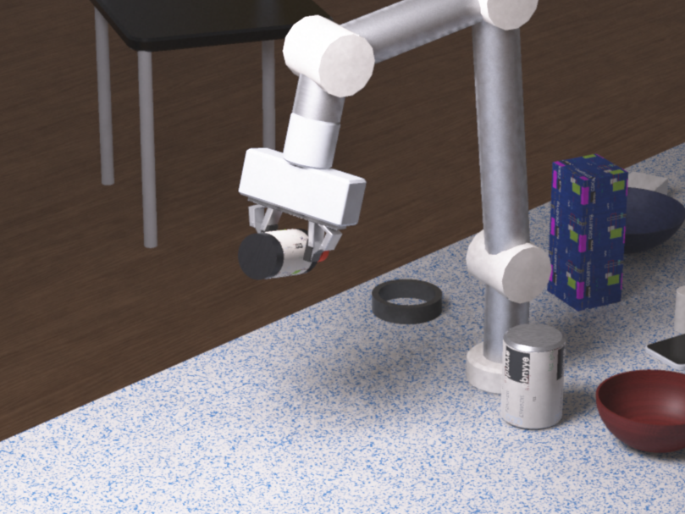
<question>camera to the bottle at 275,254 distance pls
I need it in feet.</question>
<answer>Depth: 8.4 feet.</answer>
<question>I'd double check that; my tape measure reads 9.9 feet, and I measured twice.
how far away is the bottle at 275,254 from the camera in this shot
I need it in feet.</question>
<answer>Depth: 9.9 feet.</answer>
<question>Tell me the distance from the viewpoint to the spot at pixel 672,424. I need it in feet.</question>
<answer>Depth: 10.2 feet.</answer>
